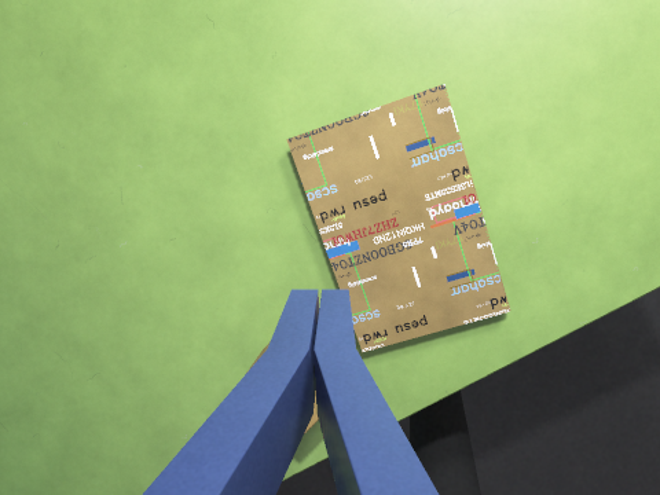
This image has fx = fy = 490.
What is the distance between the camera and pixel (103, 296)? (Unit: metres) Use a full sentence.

Seen from the camera, pixel (103, 296) lies at a depth of 0.465 m.

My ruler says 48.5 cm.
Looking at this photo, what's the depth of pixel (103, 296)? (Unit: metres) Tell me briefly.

Pixel (103, 296) is at a depth of 0.485 m.

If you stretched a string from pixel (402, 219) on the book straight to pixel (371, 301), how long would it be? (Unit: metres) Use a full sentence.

The segment joining pixel (402, 219) on the book and pixel (371, 301) has a length of 0.077 m.

